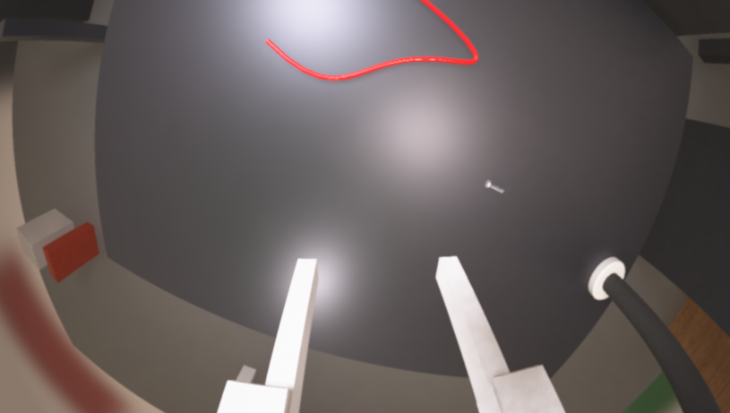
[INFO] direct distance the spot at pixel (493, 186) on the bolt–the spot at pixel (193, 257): 524 millimeters
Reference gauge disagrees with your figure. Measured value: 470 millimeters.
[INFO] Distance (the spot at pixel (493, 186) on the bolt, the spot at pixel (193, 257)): 470 millimeters
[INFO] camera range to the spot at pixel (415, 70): 292 millimeters
